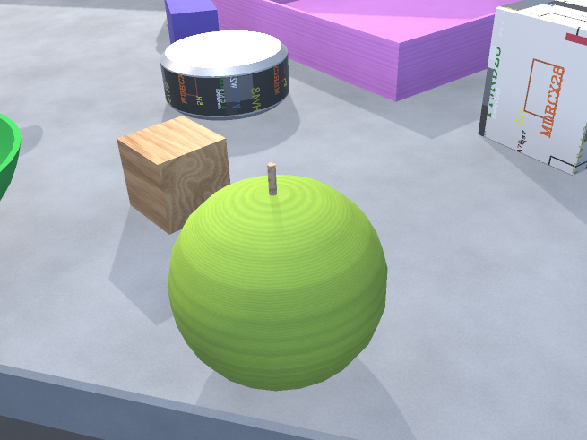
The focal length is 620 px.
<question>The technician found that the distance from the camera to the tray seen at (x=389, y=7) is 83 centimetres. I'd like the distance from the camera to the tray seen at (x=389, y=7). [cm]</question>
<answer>83 centimetres</answer>
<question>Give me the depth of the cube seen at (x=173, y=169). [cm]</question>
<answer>39 centimetres</answer>
